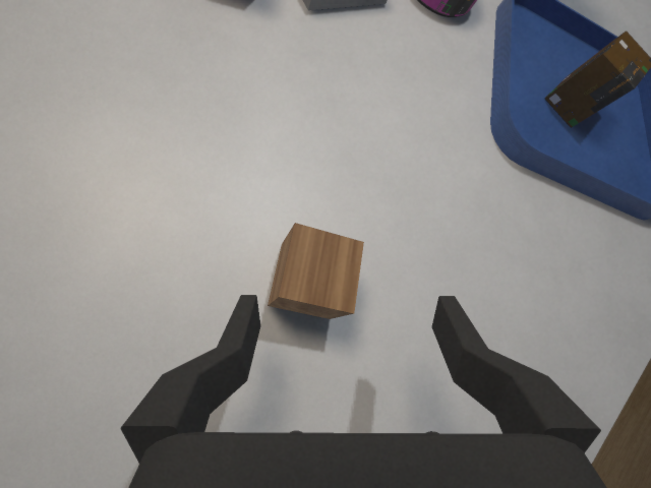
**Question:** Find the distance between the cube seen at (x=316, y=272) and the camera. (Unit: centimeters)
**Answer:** 16.8

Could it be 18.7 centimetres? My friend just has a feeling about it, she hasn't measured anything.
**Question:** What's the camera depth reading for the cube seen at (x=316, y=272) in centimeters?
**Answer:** 16.8

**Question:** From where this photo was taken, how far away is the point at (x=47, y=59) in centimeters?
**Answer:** 19.8

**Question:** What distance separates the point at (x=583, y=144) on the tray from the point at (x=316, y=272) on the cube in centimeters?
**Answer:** 34.5

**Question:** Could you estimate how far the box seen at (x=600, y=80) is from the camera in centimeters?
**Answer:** 29.9

